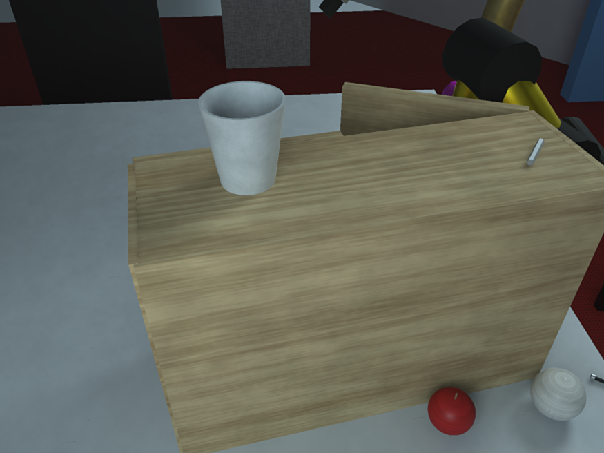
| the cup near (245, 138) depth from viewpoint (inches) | 19.9 |
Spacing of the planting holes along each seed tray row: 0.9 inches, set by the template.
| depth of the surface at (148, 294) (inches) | 19.6 |
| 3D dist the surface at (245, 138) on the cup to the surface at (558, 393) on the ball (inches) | 20.2 |
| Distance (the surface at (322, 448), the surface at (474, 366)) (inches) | 8.9 |
